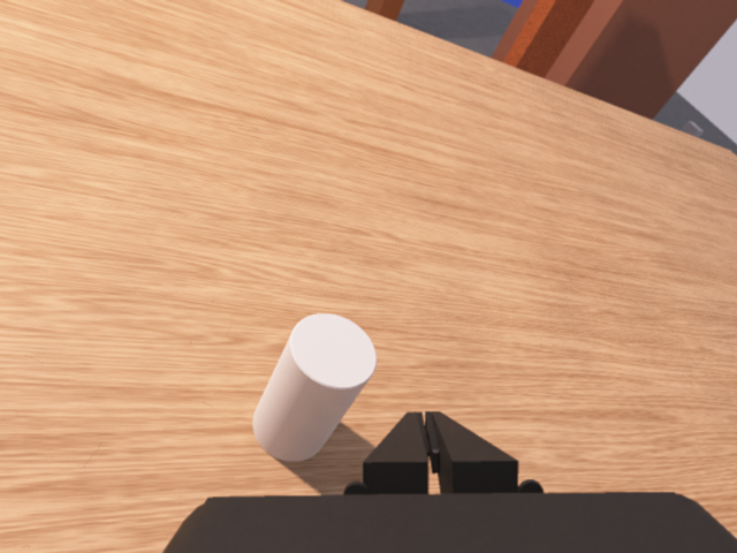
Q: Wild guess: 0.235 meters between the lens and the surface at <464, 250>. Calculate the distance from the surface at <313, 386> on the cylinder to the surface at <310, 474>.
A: 0.062 meters.
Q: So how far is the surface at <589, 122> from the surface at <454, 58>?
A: 0.235 meters.
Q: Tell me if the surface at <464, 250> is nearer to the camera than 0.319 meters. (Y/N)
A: N.
